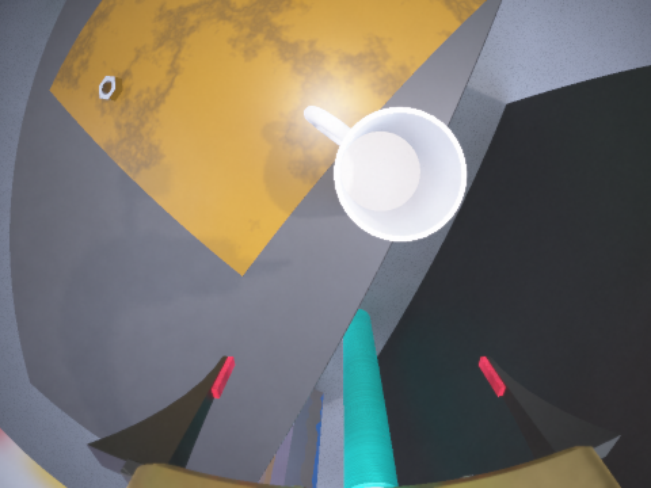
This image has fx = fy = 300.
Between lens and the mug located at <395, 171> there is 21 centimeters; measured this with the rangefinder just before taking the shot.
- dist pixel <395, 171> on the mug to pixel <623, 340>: 27.3 centimeters.
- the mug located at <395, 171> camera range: 21 centimeters.
